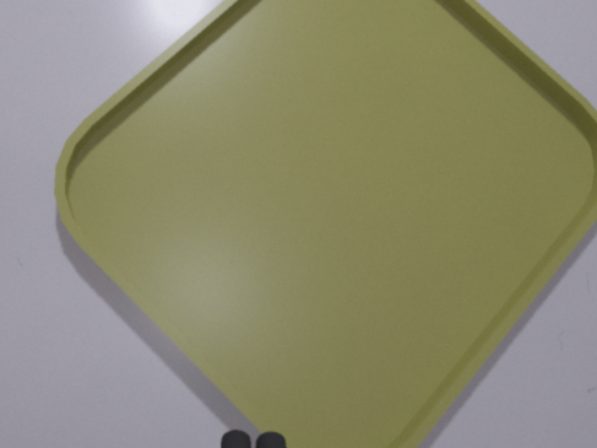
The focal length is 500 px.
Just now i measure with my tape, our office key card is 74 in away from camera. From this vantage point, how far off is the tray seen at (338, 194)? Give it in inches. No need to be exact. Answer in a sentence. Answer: The depth at the tray seen at (338, 194) is 9 in.
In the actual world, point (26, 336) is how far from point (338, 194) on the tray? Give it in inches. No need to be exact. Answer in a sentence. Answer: The 3D distance between point (338, 194) on the tray and point (26, 336) comes to 6 in.
